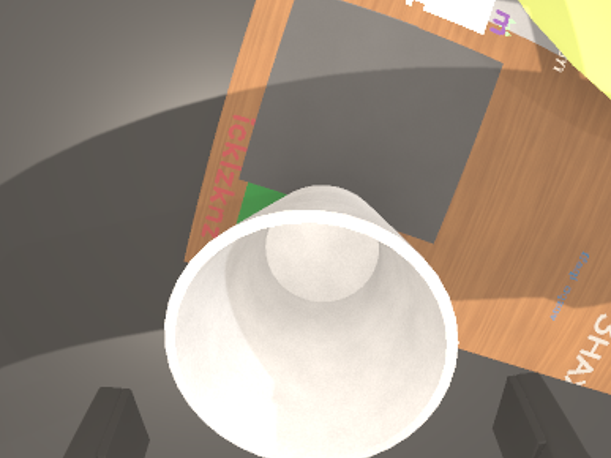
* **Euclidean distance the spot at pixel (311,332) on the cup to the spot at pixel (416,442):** 0.102 metres.
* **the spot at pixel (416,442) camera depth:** 0.23 metres.
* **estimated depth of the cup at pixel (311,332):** 0.185 metres.
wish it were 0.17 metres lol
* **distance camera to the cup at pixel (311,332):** 0.185 metres.
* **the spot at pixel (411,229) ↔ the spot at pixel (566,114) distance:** 0.084 metres.
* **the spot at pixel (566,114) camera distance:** 0.178 metres.
